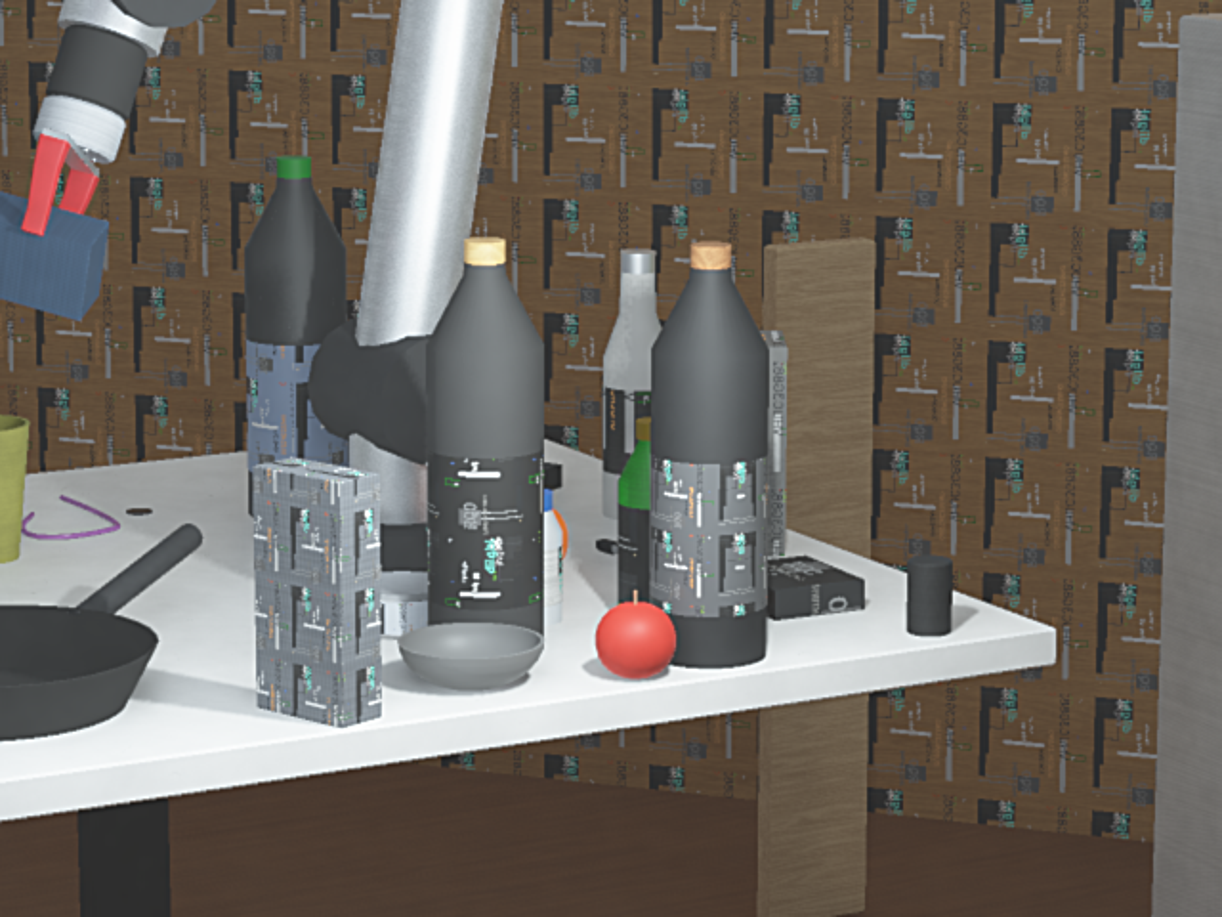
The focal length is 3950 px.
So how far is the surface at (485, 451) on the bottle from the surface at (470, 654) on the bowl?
0.5 feet
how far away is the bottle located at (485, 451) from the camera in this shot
9.6 feet
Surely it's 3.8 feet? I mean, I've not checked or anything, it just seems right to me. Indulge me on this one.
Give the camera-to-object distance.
9.6 feet
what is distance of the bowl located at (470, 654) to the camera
9.6 feet
